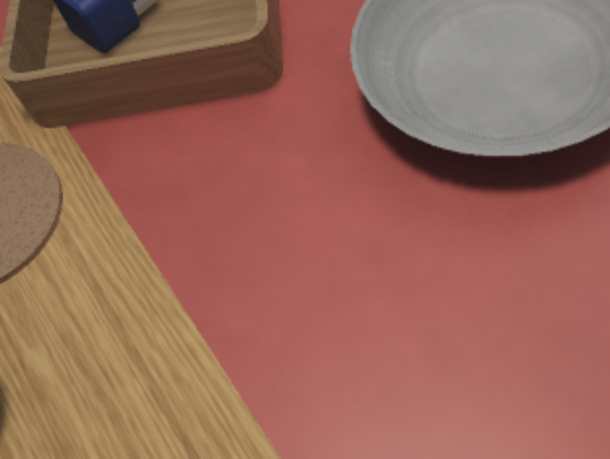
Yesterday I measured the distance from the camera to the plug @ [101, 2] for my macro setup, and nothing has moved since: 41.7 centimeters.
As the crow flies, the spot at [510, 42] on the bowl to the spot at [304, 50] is 10.2 centimeters.
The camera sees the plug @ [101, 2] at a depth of 41.7 centimeters.
